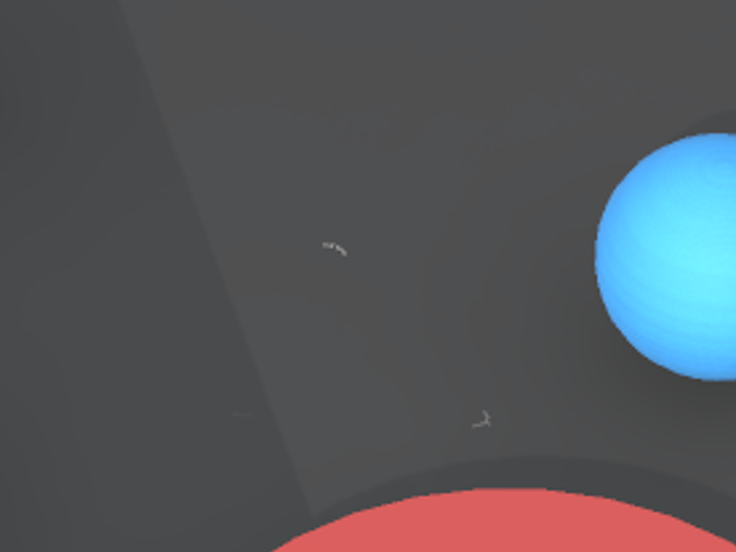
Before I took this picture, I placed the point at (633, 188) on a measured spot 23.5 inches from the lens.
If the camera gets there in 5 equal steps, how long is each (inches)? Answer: It works out to 4.7 inches.
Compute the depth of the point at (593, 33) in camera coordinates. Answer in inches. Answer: The camera is 26.6 inches from the point at (593, 33).
